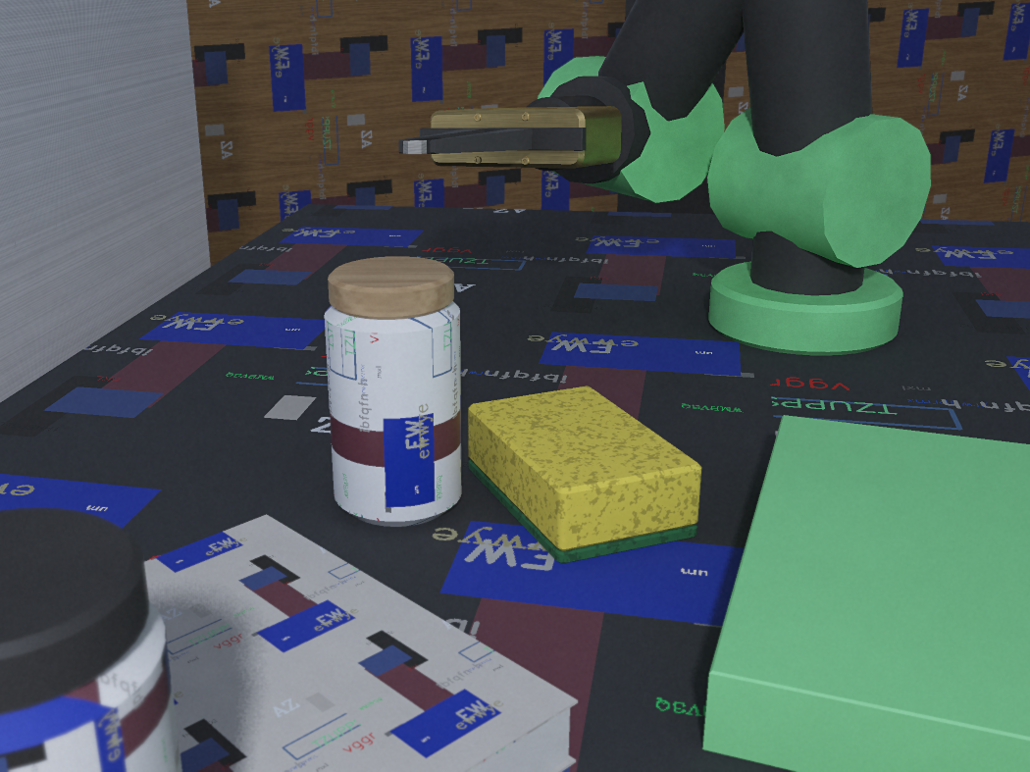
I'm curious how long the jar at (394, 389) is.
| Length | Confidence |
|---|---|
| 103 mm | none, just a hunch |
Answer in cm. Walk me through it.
Depth ≈ 54.4 cm
Edge pixels: (391, 257), (395, 526)
Apparent size = √((395 - 391)² + (526 - 257)²) = 269 px
Focal length ≈ 1130 px
Actual size = depth · apparent size / focal length = 54.4 · 269 / 1130 = 13.0 cm
